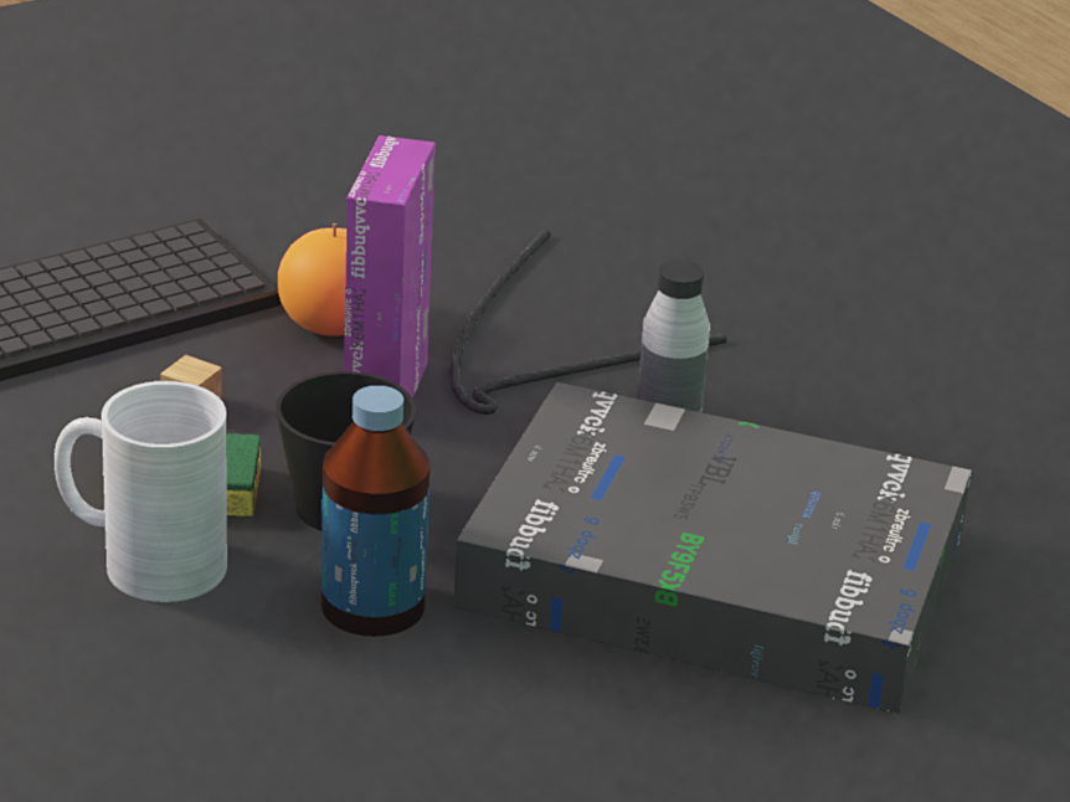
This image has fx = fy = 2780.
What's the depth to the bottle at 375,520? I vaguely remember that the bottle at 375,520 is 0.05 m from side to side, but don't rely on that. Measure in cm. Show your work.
True size ≈ 6.3 cm
Opposite edges: (323, 510), (427, 512)
Size in pixels = √((427 - 323)² + (512 - 510)²) = 104 px
Distance from the camera = focal length × true size / size in pixels = 2780 × 6.3 / 104 = 168.4 cm
